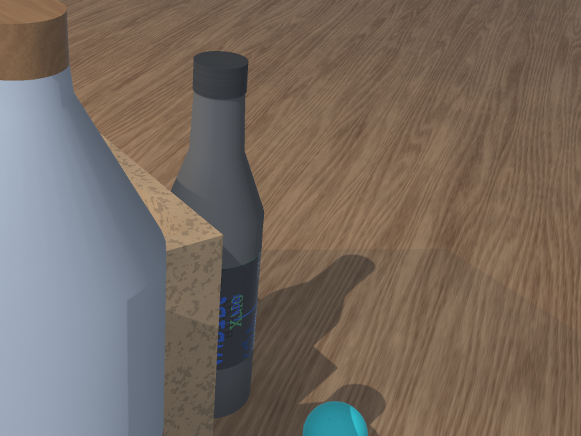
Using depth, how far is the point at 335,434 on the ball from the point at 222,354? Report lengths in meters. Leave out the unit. 0.085
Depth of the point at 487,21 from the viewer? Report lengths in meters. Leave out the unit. 1.466
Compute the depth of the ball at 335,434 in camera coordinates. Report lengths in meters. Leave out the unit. 0.493
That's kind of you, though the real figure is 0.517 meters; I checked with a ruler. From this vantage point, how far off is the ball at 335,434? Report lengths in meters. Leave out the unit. 0.517
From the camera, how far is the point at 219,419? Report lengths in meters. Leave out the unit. 0.57
